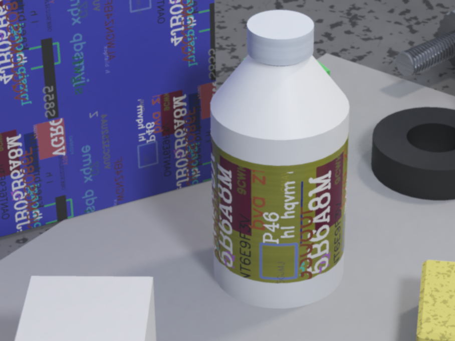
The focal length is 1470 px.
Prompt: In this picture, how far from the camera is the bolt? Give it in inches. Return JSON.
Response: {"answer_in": 35.1}

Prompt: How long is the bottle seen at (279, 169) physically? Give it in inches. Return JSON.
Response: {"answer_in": 5.6}

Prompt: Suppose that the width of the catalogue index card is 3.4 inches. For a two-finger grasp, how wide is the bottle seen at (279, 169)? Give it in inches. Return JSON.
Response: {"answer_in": 2.5}

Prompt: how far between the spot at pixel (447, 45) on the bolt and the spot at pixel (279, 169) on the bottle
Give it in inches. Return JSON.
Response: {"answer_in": 10.3}

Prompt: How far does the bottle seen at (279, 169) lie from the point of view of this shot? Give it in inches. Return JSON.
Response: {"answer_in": 26.1}

